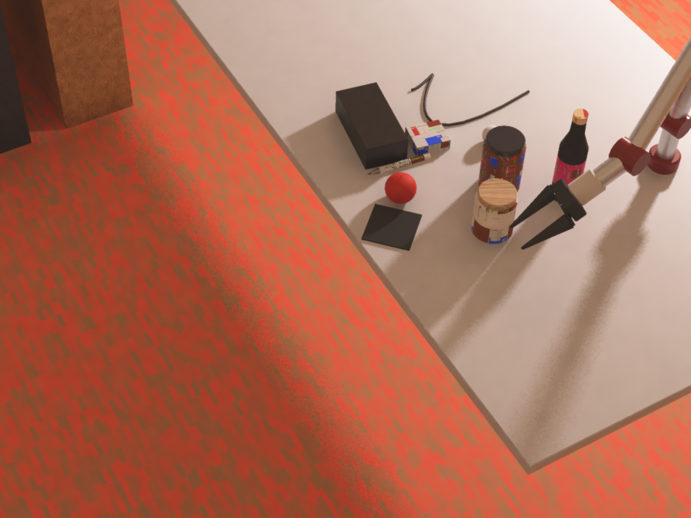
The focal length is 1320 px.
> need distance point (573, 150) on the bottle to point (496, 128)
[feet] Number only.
0.5
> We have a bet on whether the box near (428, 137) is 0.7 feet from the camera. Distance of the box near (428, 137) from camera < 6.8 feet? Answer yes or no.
no
